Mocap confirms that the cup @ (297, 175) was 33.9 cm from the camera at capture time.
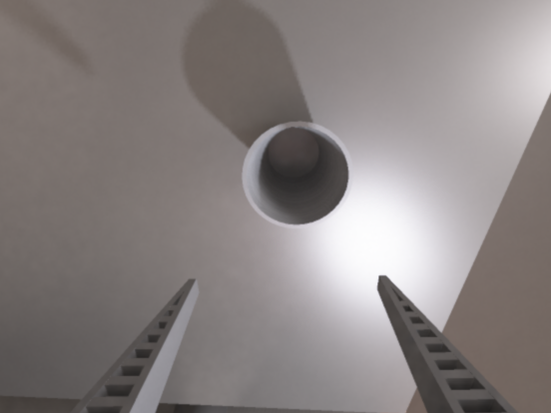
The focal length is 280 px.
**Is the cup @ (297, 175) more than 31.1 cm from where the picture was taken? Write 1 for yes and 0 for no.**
1

